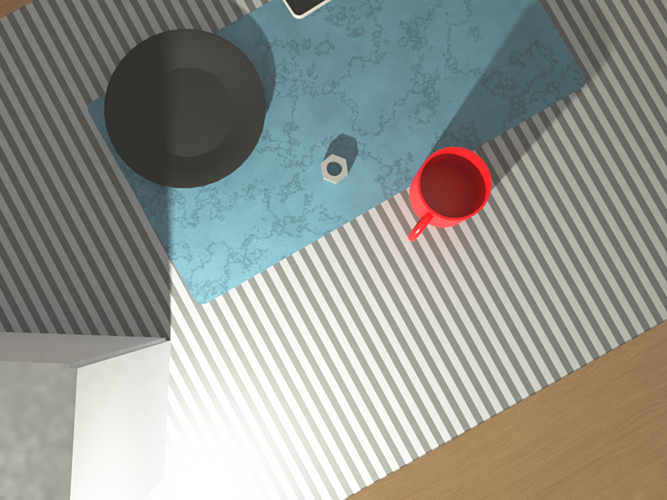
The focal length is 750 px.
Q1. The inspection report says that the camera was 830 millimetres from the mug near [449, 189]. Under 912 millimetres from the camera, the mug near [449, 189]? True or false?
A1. true

